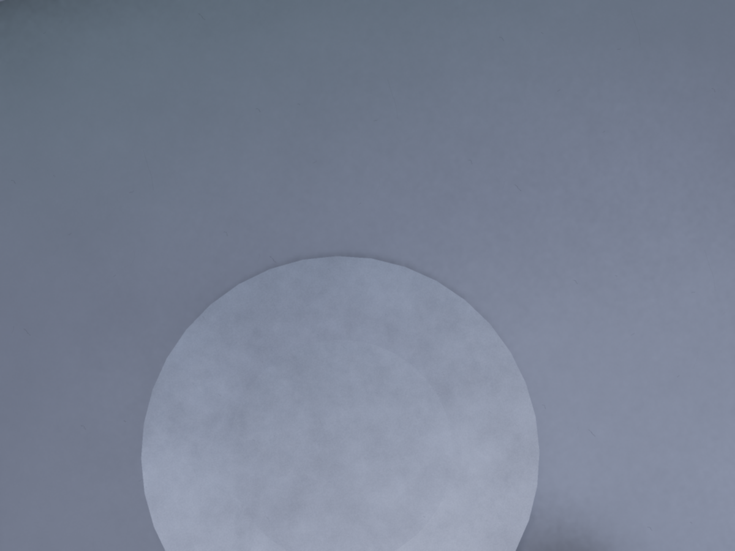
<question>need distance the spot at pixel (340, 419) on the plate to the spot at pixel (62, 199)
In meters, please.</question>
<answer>0.212 meters</answer>
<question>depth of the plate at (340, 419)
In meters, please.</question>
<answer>0.555 meters</answer>
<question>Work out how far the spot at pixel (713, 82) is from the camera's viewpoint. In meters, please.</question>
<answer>0.566 meters</answer>
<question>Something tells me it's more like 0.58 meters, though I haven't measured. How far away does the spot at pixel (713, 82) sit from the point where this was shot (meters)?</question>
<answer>0.566 meters</answer>
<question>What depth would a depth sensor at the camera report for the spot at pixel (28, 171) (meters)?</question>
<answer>0.564 meters</answer>
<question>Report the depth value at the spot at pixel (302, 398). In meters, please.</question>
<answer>0.556 meters</answer>
